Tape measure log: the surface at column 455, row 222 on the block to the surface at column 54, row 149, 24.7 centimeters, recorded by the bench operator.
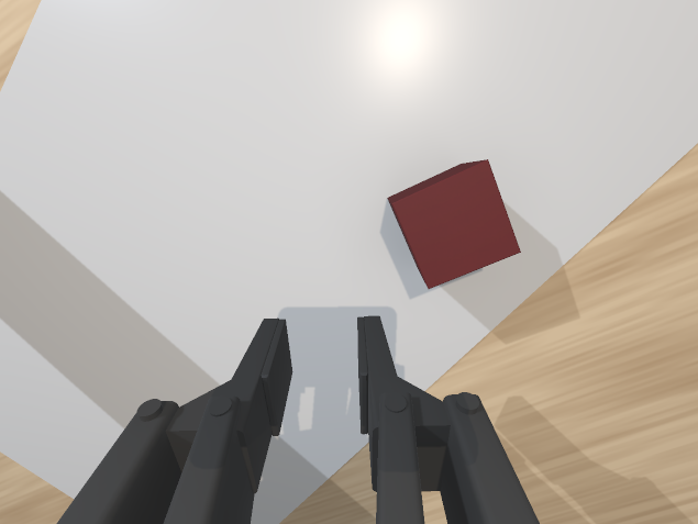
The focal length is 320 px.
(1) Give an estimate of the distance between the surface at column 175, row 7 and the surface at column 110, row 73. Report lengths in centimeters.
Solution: I get 5.4 centimeters.
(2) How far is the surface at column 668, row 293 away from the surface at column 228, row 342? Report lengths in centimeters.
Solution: I get 28.9 centimeters.
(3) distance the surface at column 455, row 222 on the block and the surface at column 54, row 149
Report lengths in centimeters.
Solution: No need to estimate: it's 24.7 centimeters.
